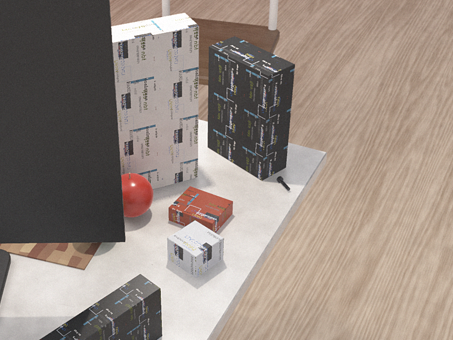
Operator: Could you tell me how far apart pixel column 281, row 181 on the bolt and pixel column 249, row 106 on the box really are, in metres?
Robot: ~0.15 metres.
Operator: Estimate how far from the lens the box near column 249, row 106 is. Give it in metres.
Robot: ~1.31 metres.
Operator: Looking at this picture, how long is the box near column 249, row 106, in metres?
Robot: ~0.22 metres.
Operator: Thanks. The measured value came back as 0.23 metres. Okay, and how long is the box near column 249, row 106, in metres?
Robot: 0.23 metres.
